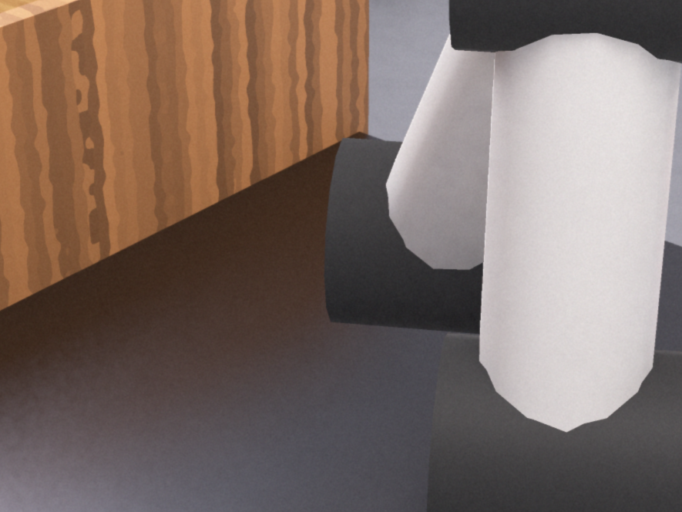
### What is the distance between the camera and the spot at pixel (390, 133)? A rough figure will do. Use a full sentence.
The scene depth at the spot at pixel (390, 133) is 3.17 meters.

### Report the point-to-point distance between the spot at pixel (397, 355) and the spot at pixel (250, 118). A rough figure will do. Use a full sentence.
The spot at pixel (397, 355) and the spot at pixel (250, 118) are 0.28 meters apart.

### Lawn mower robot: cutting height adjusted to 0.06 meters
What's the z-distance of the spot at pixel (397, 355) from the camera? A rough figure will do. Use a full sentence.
The camera is separated from the spot at pixel (397, 355) by 1.07 meters.

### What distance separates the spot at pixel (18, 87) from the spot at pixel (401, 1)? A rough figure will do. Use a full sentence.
The straight-line distance between the spot at pixel (18, 87) and the spot at pixel (401, 1) is 2.8 meters.

